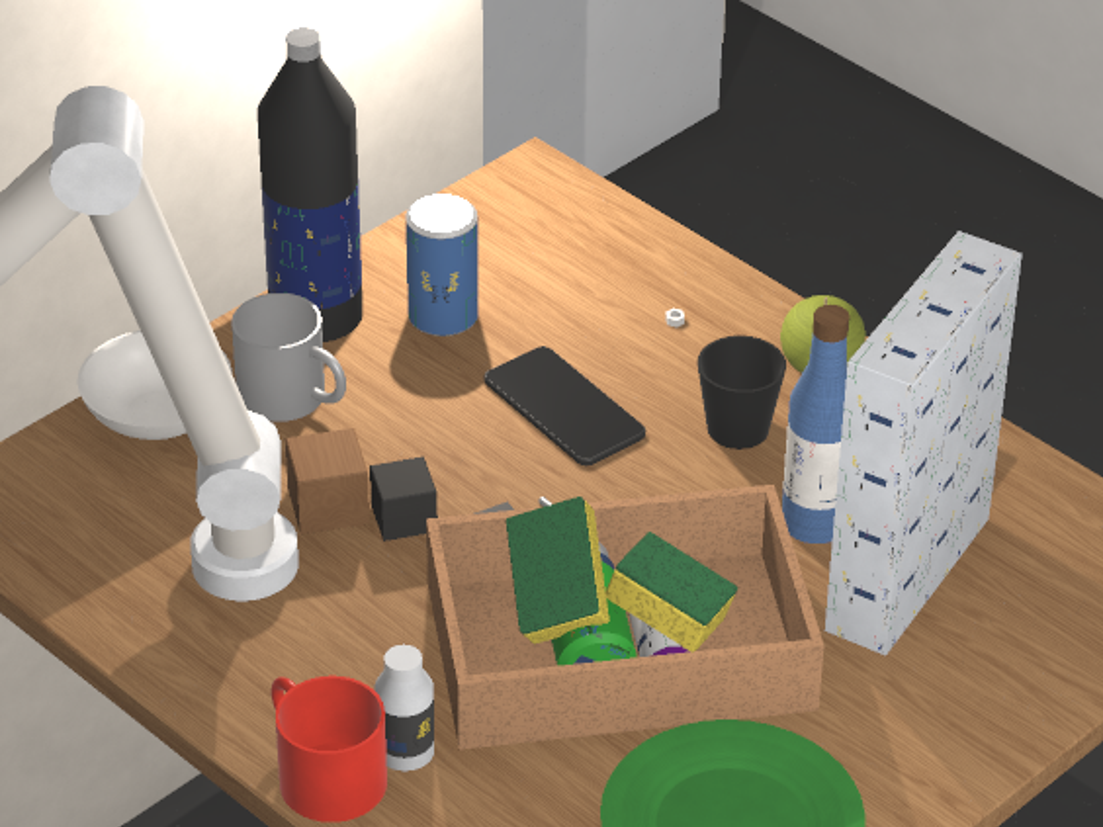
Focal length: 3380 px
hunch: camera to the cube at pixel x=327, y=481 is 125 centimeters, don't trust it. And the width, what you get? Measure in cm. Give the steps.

Depth ≈ 291.6 cm
Endpoints: (288, 487), (367, 475)
Apparent size = √((367 − 288)² + (487 − 475)²) = 80 px
Physical size = depth × apparent size / focal length = 291.6 × 80 / 3380 = 6.9 cm
